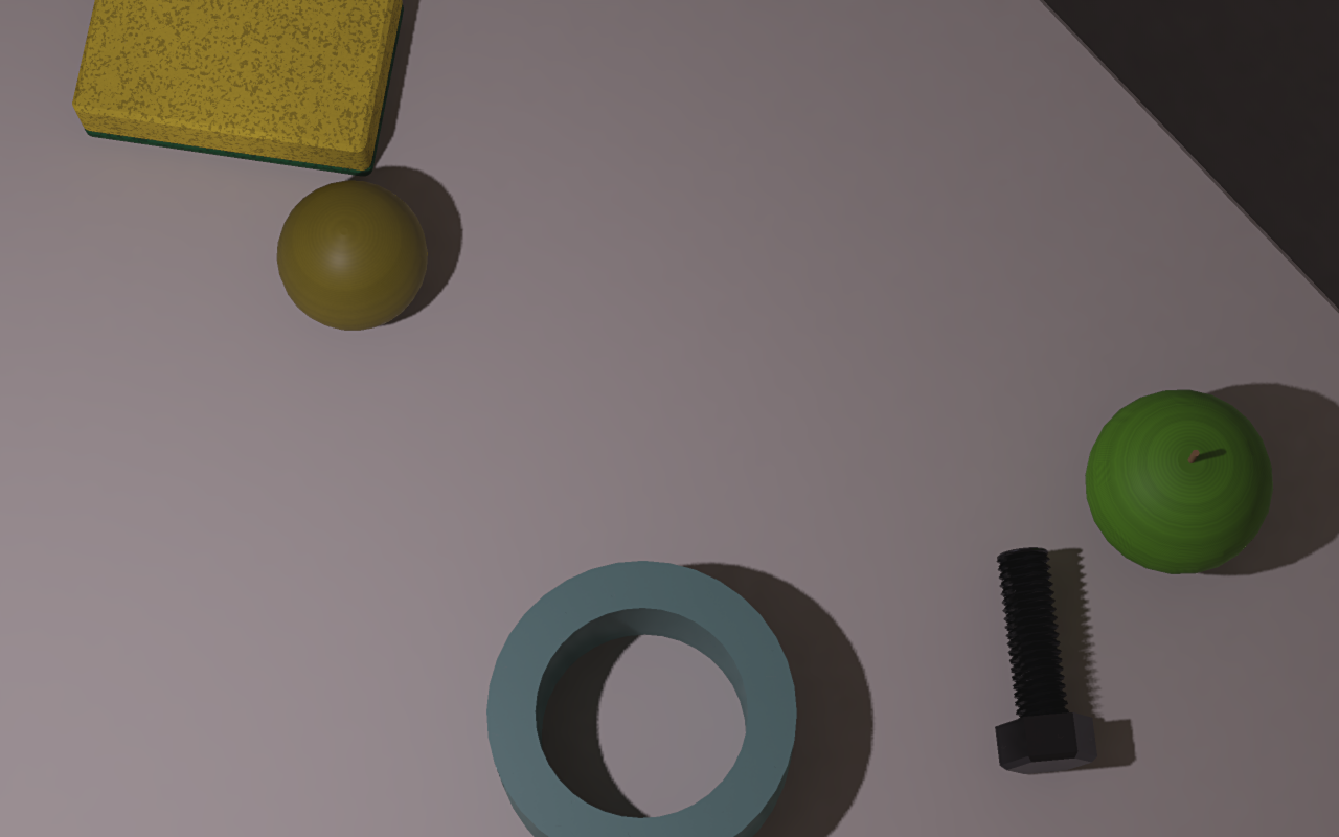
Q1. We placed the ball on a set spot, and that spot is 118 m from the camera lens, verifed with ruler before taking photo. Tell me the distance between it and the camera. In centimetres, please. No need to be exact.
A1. 118 m can't be right. It looks like about 118cm.

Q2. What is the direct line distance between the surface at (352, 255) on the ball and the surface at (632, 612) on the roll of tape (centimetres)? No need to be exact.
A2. ~17cm

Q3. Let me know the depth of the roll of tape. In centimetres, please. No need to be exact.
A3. ~115cm

